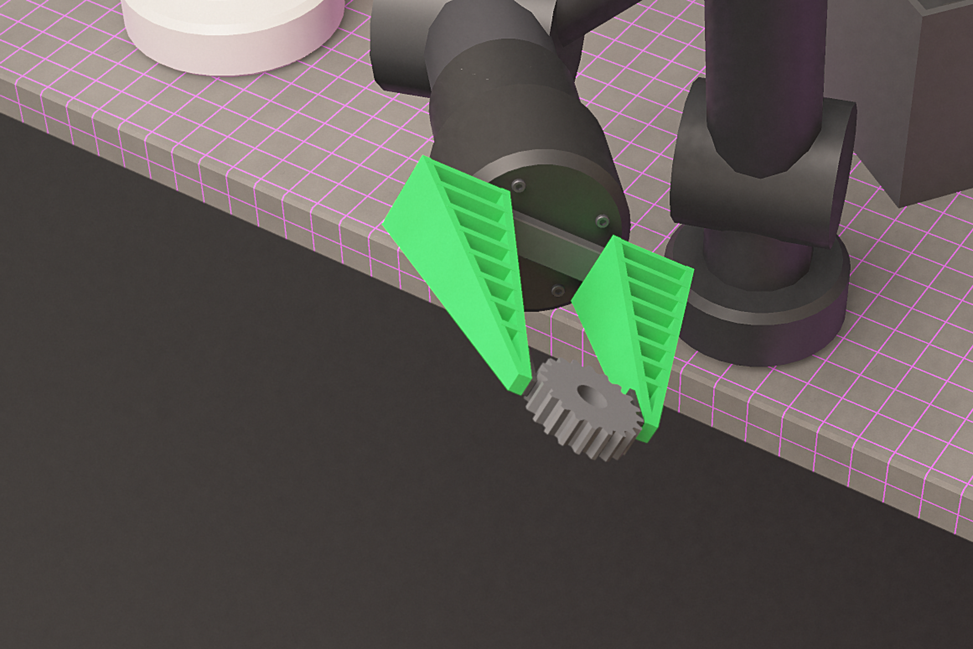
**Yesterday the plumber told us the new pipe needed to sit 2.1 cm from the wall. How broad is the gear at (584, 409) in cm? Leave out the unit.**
4

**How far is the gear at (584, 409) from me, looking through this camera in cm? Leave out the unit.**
71

